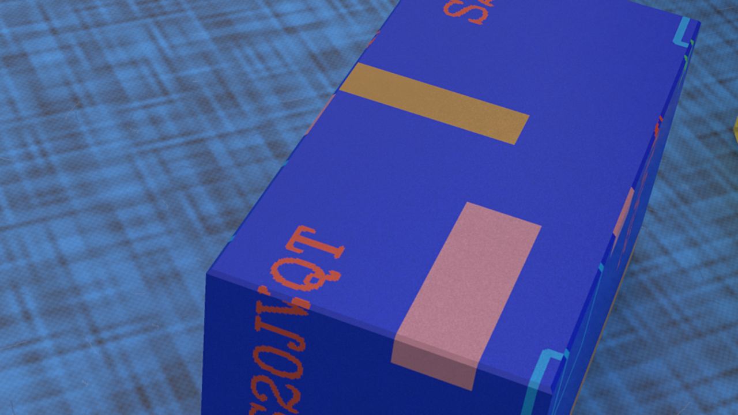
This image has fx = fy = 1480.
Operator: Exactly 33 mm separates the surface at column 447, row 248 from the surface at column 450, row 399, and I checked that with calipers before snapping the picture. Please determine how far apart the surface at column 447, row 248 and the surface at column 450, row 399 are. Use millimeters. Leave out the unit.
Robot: 33
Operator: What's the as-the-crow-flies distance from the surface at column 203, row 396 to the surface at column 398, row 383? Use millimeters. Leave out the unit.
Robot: 49
